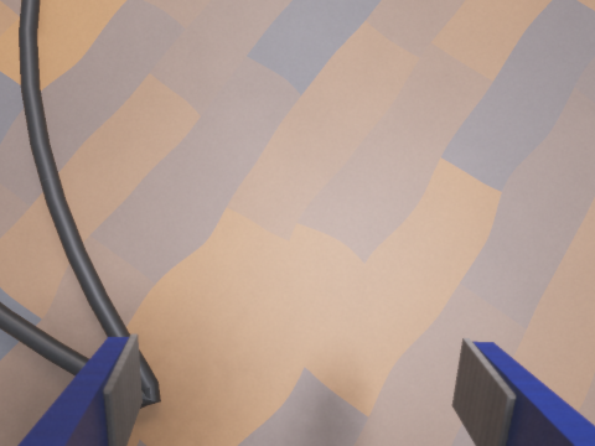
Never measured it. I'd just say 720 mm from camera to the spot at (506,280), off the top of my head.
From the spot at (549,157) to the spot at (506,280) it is 53 mm.
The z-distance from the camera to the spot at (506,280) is 184 mm.
